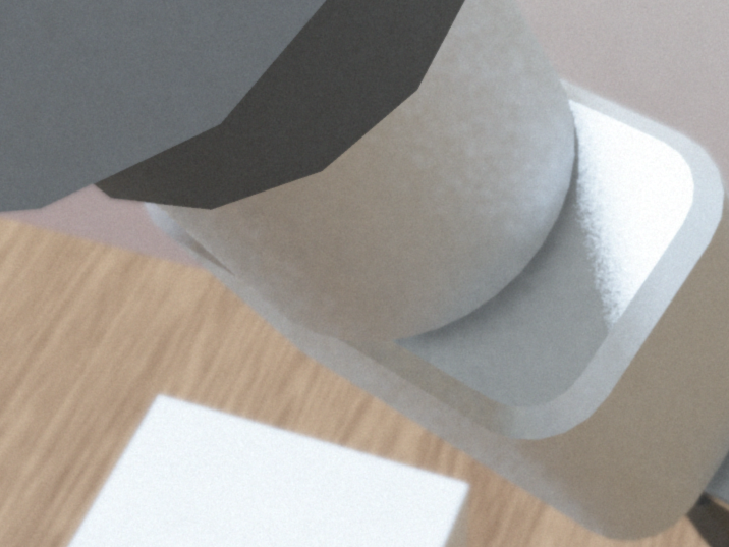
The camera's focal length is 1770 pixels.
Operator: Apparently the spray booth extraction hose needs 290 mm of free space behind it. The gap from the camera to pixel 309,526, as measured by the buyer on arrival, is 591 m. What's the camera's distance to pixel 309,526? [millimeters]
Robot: It looks closer to 591 mm, so I'd double-check that 591 m.
